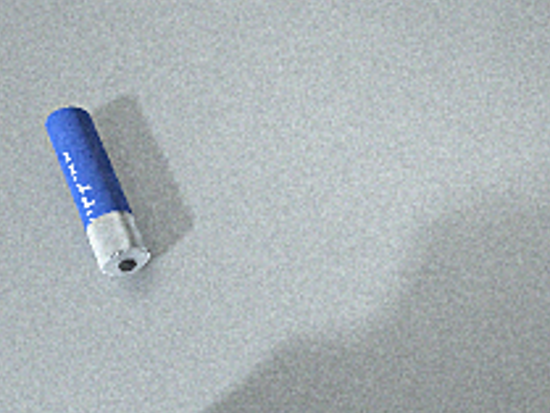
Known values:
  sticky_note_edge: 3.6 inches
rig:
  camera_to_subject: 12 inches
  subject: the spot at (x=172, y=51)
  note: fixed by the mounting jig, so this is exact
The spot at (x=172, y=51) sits 12 inches from the camera.
